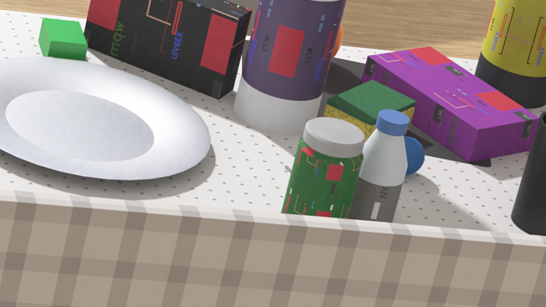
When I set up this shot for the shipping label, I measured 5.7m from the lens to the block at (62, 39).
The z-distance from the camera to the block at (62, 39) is 5.7m.
